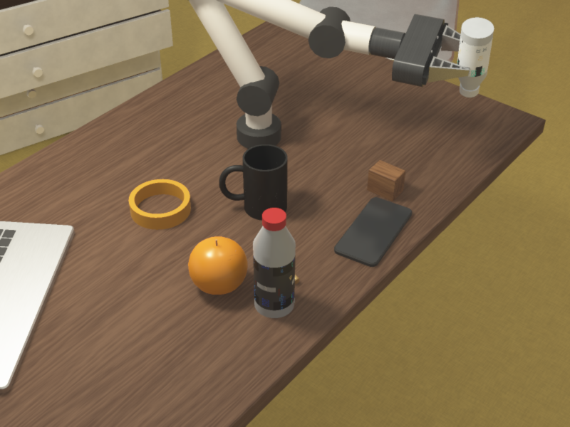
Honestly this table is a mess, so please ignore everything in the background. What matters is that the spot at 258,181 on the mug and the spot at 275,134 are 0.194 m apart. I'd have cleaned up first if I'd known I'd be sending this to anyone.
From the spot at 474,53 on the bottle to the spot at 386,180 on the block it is 0.229 m.
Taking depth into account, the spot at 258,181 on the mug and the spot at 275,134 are 0.194 m apart.
